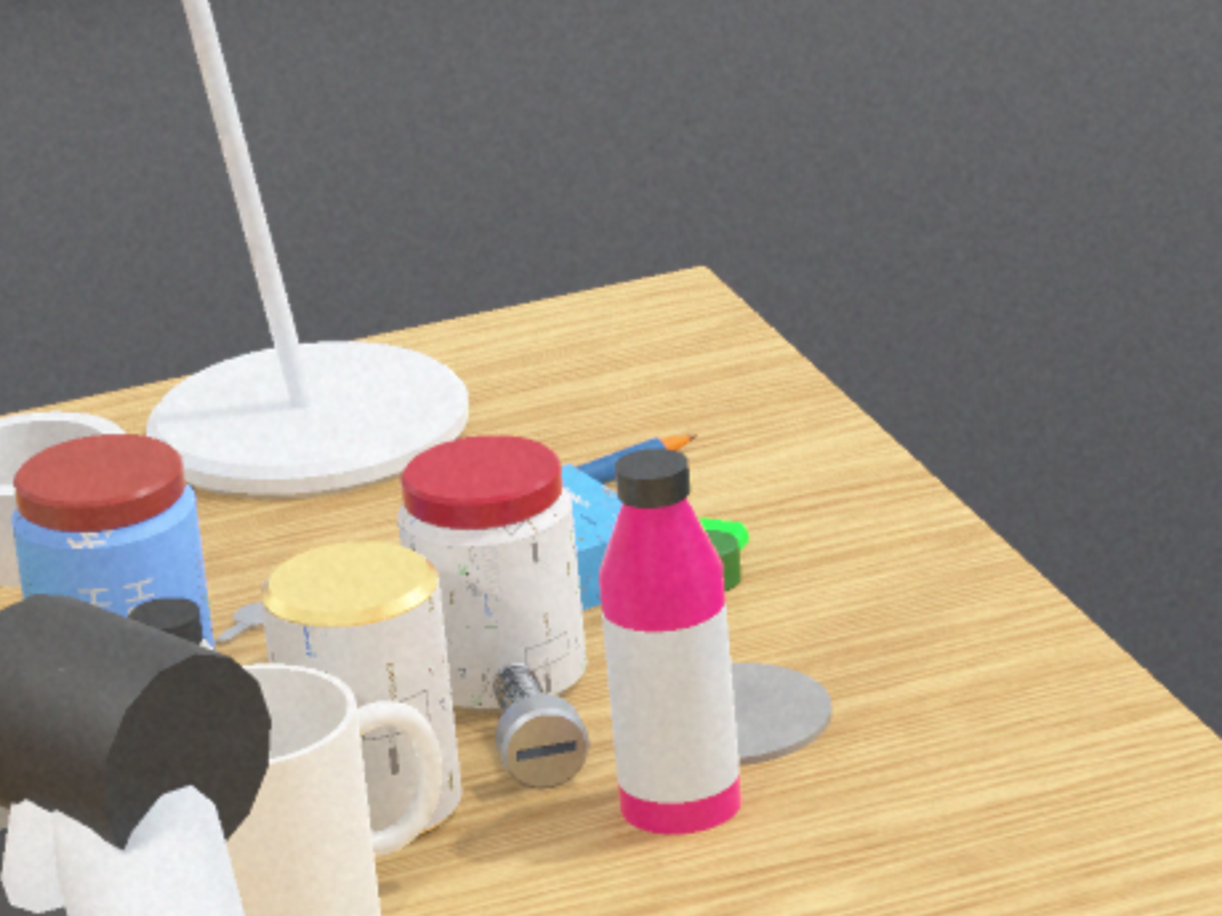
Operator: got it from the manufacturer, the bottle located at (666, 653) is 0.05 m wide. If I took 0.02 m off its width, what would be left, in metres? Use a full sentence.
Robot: Going by the figure you gave, it's 0.03 m.
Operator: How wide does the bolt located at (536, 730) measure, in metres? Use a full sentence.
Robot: The bolt located at (536, 730) has a width of 0.04 m.
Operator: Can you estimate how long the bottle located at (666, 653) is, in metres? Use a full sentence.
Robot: The overall length of the bottle located at (666, 653) works out to 0.16 m.
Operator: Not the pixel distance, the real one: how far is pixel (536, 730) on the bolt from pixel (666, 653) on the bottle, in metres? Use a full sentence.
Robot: Going straight from pixel (536, 730) on the bolt to pixel (666, 653) on the bottle covers 0.09 m.
